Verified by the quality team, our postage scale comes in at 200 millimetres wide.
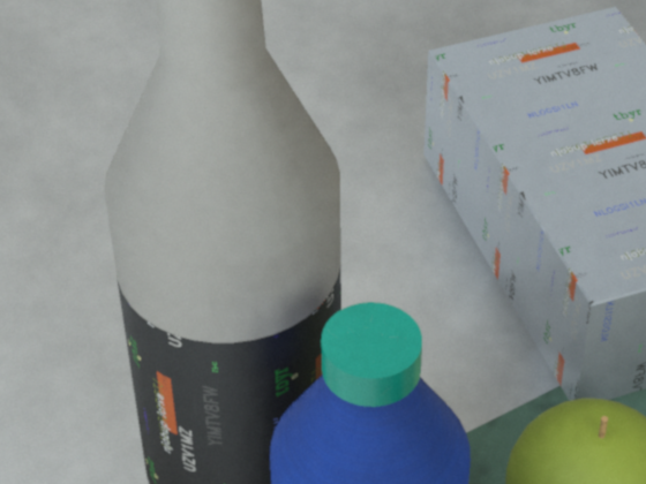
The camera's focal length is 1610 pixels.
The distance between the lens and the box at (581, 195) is 682 millimetres.
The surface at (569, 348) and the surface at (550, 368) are 30 millimetres apart.
